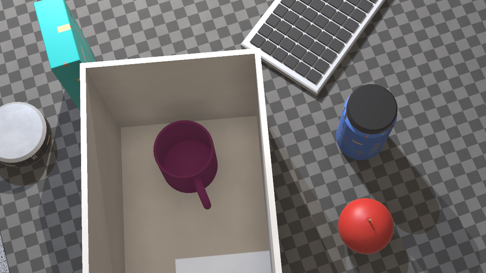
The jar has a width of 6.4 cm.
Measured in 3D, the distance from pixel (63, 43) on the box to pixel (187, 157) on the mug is 23.9 cm.
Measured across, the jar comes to 6.4 cm.
